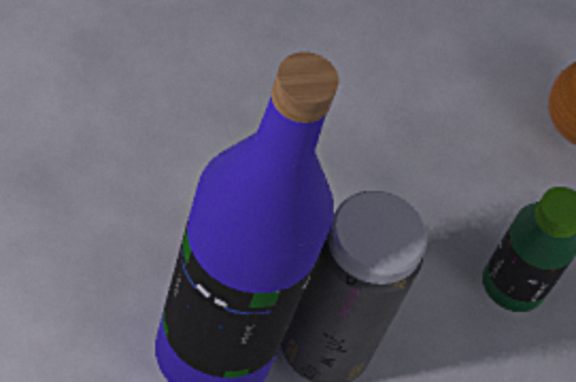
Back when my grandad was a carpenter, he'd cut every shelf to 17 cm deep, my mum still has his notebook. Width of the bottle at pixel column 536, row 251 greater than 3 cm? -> yes
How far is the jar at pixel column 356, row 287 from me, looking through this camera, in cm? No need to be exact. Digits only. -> 93
